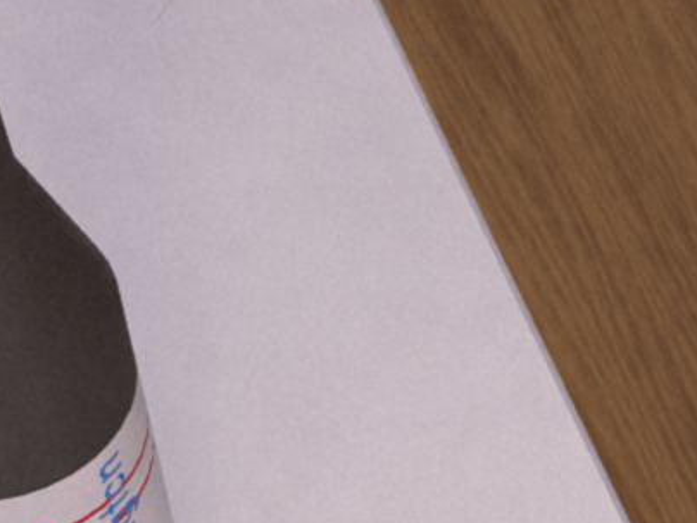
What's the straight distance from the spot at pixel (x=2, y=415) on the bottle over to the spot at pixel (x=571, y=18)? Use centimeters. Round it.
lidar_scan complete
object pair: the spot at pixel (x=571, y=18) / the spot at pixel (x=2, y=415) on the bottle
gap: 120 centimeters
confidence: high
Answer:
120 centimeters.
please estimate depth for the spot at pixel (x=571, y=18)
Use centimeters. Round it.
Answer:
179 centimeters.
